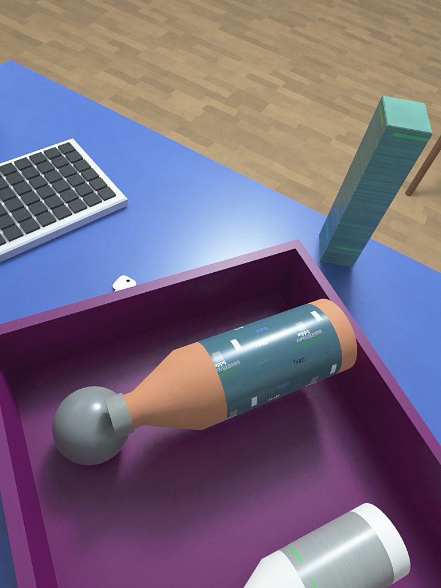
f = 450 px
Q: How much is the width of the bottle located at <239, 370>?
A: about 6.1 cm
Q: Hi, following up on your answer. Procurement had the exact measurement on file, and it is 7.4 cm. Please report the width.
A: 7.4 cm
